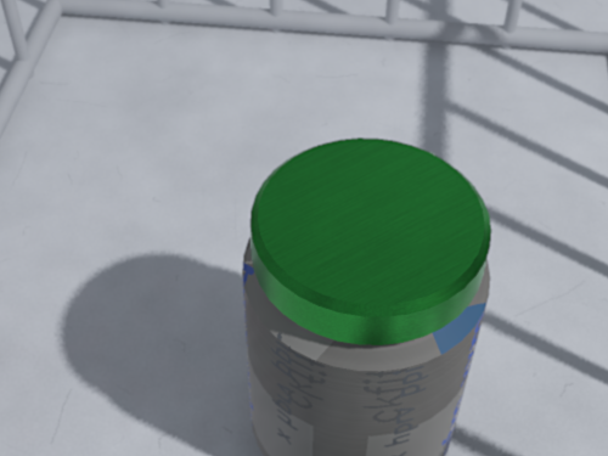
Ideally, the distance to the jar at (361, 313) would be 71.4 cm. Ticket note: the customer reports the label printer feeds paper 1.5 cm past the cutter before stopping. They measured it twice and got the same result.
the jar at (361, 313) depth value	20.8 cm
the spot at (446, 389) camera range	24.1 cm
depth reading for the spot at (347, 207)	22.8 cm
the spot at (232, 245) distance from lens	34.8 cm
